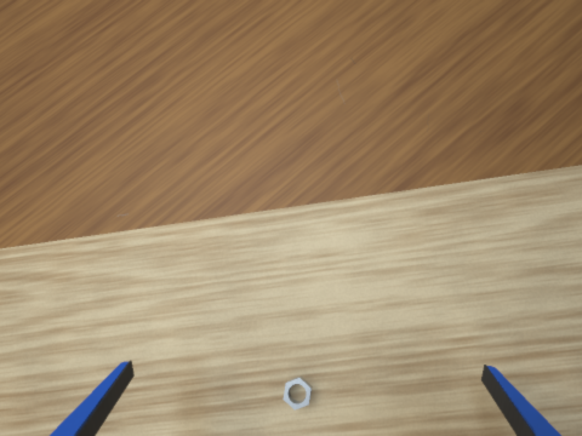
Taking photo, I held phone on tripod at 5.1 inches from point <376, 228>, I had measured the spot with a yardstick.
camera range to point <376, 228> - 5.1 inches
